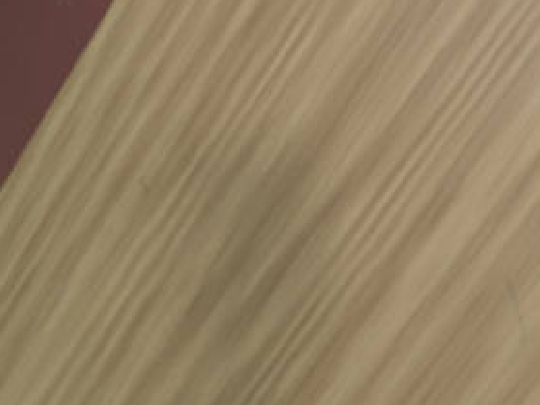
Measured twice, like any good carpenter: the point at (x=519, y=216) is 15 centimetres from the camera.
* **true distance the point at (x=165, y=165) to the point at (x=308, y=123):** 3.5 centimetres
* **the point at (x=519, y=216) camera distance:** 15 centimetres
